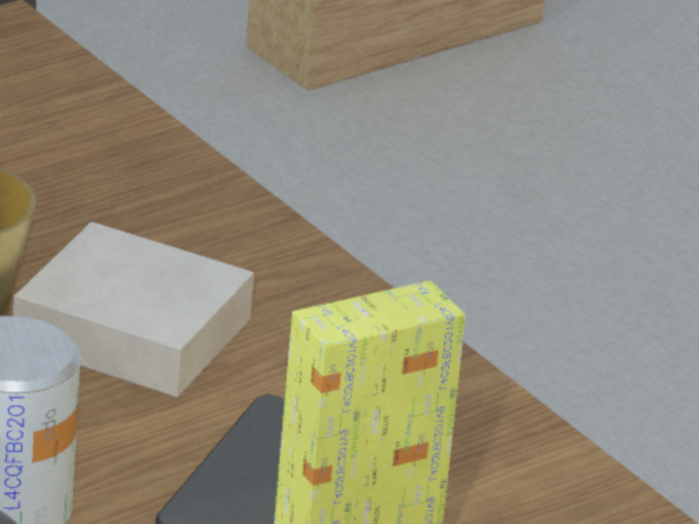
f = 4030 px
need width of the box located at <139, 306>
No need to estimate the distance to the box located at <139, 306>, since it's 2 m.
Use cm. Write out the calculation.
Distance from the camera ~ 200.0 cm (as stated)
Edge pixels: (34, 278), (229, 338)
Size in pixels = sqrt((229 - 34)**2 + (338 - 278)**2) = 204 px
True size = distance from the camera * size in pixels / focal length = 200.0 * 204 / 4030 = 10.1 cm
